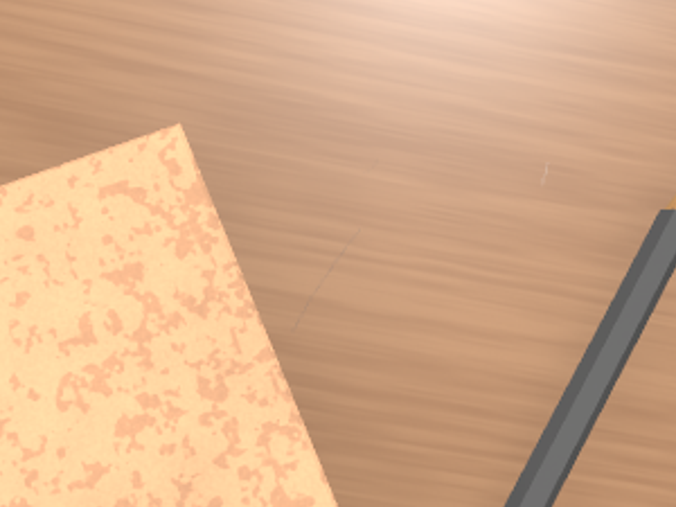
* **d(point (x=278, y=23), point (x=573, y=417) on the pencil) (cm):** 10
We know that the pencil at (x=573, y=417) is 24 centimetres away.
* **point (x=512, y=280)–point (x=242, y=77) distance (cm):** 6.9
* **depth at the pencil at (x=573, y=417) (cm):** 24
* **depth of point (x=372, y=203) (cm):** 25.6
